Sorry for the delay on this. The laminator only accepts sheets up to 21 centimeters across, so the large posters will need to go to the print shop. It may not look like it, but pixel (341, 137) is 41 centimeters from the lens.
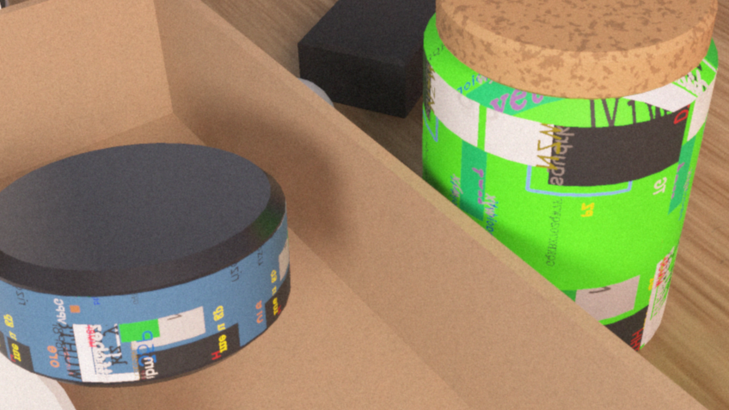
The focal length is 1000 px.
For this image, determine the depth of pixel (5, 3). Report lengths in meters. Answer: approx. 0.521m
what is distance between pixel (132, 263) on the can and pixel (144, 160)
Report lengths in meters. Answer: approx. 0.077m
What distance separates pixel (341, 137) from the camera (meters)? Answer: 0.41m
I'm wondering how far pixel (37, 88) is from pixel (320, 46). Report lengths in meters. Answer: approx. 0.153m
